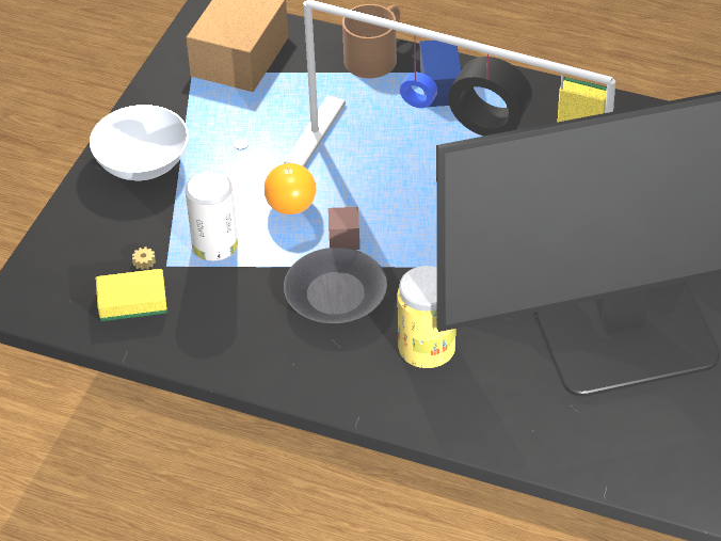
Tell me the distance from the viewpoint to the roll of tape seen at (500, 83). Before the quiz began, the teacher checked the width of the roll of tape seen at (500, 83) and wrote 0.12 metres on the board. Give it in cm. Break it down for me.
Physical size = 12.0 cm (given)
Endpoints: (458, 77), (523, 116)
Size in pixels = √((523 − 458)² + (116 − 77)²) = 76 px
Focal length ≈ 2050 px
Distance from the camera = focal length × physical size / size in pixels = 2050 × 12.0 / 76 = 323.7 cm
